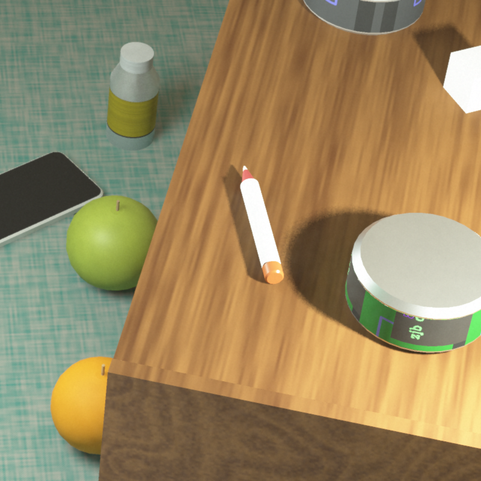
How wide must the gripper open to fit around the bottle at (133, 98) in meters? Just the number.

0.045

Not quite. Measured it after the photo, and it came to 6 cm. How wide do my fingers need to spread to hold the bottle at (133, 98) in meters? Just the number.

0.06

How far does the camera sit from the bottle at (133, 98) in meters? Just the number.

2.31

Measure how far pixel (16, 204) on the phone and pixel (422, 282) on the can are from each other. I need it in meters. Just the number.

0.945

